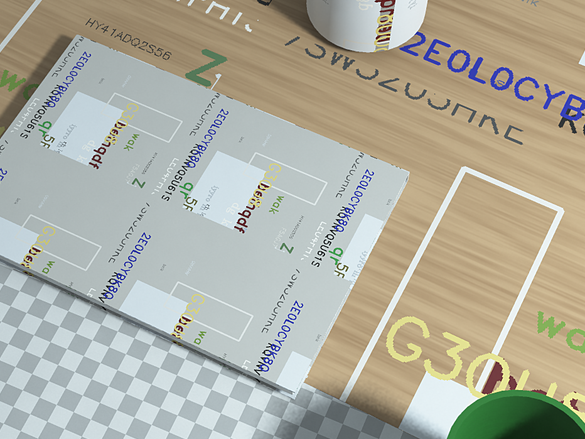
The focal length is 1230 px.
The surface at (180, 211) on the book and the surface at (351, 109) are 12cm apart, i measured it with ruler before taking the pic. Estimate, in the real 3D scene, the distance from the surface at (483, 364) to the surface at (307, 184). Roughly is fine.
13cm
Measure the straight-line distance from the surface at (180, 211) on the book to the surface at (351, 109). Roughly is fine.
12cm
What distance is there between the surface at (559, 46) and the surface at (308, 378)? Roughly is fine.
26cm
